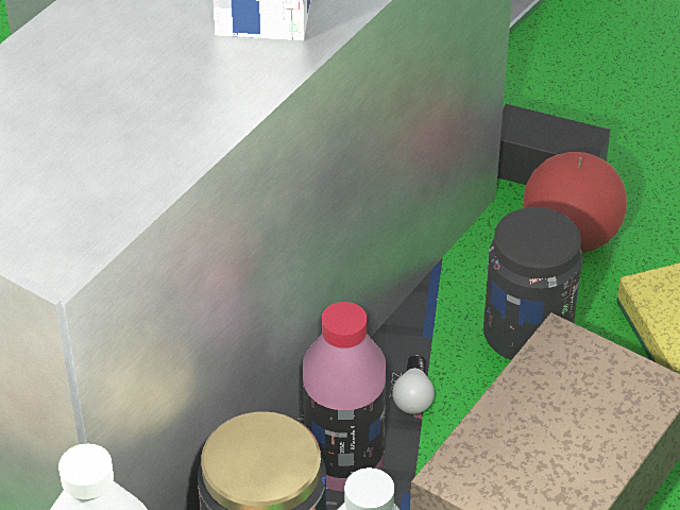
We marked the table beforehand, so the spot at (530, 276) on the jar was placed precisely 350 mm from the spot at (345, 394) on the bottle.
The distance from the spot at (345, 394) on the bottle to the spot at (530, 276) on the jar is 350 mm.
